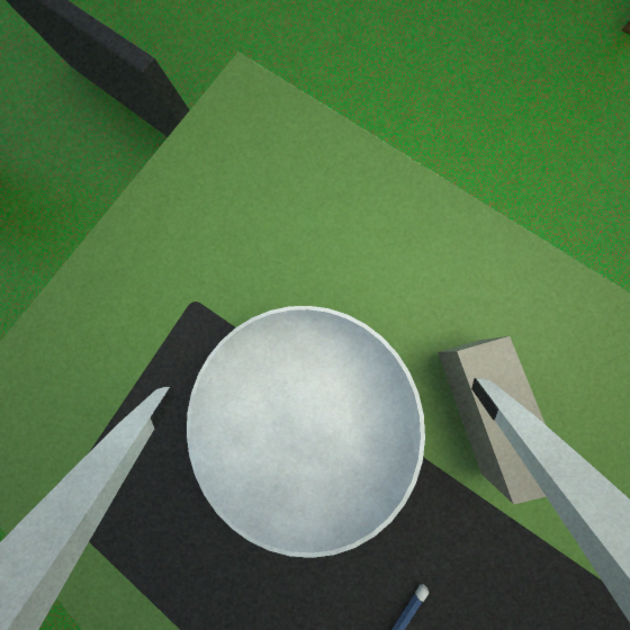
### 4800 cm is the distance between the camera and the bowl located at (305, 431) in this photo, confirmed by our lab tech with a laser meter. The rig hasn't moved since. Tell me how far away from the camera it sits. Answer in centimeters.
It looks closer to 27 cm, so I'd double-check that 4800 cm.

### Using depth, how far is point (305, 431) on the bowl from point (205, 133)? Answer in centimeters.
About 32.7 cm.

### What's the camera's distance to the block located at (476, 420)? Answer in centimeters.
About 22.2 cm.

